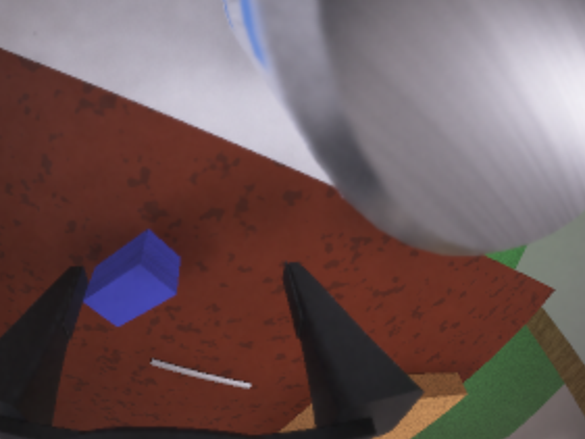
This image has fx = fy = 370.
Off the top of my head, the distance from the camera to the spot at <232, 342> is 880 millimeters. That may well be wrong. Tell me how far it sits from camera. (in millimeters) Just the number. 214
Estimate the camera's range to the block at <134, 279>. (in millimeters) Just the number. 142
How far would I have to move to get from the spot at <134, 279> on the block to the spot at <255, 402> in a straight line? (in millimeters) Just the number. 174
